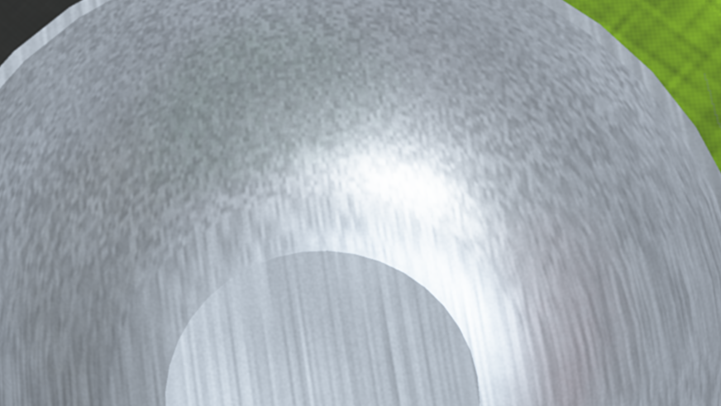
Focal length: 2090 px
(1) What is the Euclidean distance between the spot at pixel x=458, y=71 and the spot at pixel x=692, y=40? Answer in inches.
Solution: Roughly 2.7 inches.
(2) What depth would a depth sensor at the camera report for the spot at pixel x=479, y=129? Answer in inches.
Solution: It's roughly 17.6 inches from the lens.
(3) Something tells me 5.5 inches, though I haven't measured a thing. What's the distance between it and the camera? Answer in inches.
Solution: The camera is 17.6 inches from the spot at pixel x=479, y=129.
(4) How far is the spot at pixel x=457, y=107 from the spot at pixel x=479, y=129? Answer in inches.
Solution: About 0.3 inches apart.
